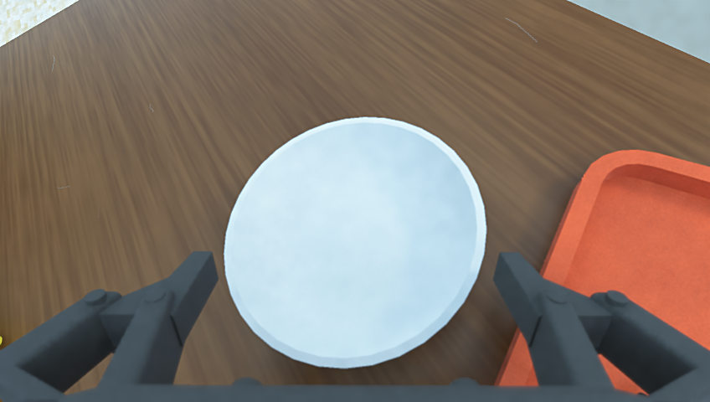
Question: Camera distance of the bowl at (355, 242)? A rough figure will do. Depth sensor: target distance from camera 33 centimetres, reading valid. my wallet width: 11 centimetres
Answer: 33 centimetres.

